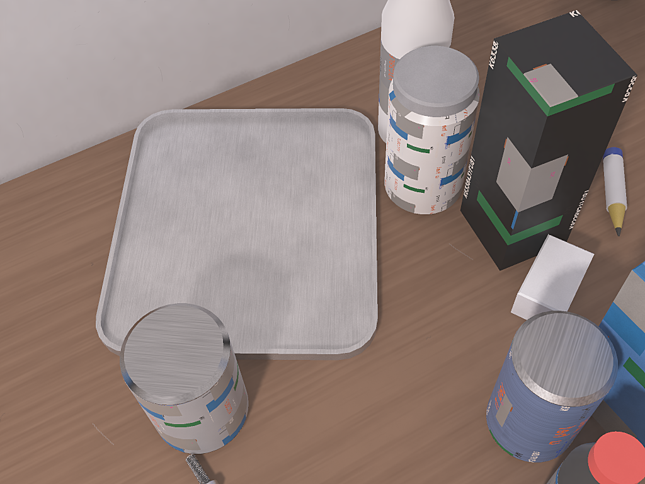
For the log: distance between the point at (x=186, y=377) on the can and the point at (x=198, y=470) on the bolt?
About 104 millimetres
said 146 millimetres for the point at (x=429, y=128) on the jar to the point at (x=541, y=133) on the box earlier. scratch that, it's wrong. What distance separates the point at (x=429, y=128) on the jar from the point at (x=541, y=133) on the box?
About 104 millimetres
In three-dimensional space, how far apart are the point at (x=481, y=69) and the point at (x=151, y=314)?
About 450 millimetres
